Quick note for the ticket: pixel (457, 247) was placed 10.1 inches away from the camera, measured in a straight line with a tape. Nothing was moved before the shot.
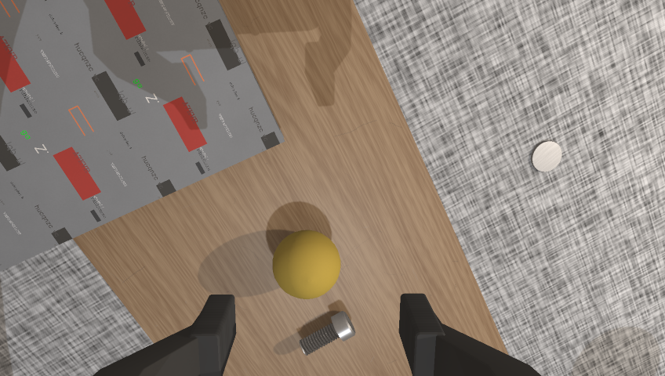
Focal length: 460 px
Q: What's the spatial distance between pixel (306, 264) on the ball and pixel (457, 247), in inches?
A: Approximately 3.7 inches.
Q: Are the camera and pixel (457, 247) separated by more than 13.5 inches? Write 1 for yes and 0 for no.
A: 0
